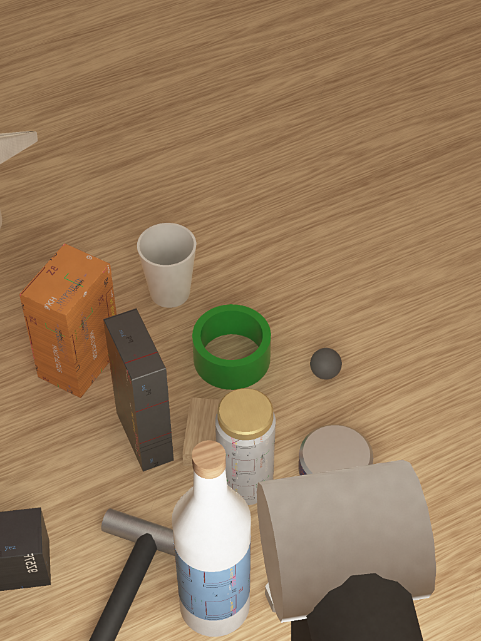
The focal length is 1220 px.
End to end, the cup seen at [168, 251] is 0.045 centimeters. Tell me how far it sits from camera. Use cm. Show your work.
0.045 centimeters can't be right, so I'll go by the picture.
Real size: about 10.9 cm
Opposite edges: (166, 223), (166, 307)
Apparent size = 307 - 223 = 84 px
Distance from the camera = focal length * real size / apparent size = 1220 * 10.9 / 84 = 158.3 cm
